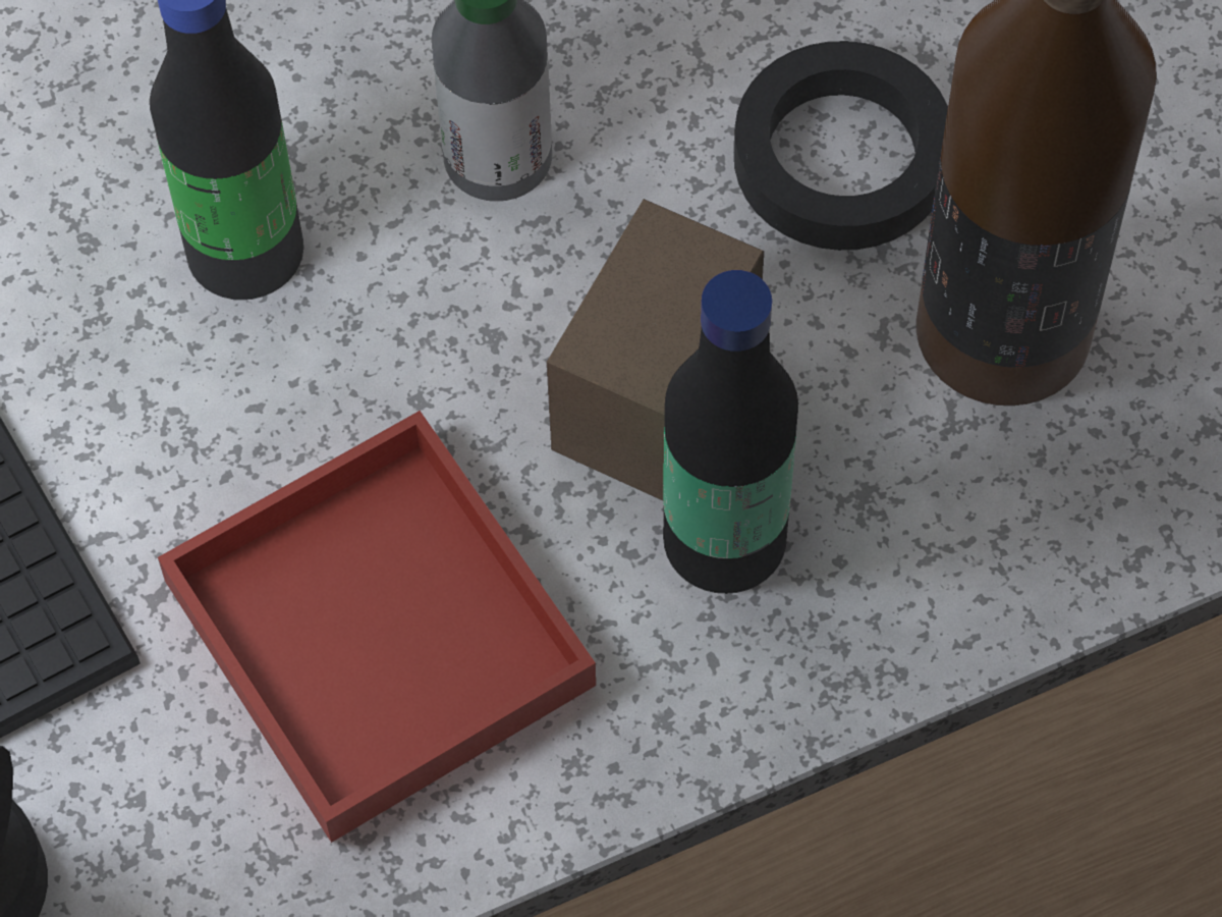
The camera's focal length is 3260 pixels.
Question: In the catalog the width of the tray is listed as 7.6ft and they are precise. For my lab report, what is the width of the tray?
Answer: Roughly 0.5ft. The 7.6ft figure must have the wrong number or unit.

